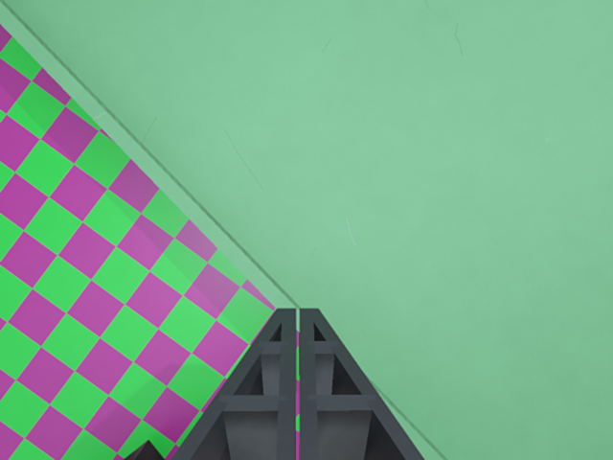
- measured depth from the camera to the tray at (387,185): 14.5 centimeters
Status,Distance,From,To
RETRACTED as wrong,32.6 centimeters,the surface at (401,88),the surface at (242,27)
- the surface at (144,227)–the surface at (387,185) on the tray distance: 7.3 centimeters
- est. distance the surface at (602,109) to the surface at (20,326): 18.5 centimeters
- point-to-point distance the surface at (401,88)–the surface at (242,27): 5 centimeters
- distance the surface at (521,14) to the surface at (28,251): 16.3 centimeters
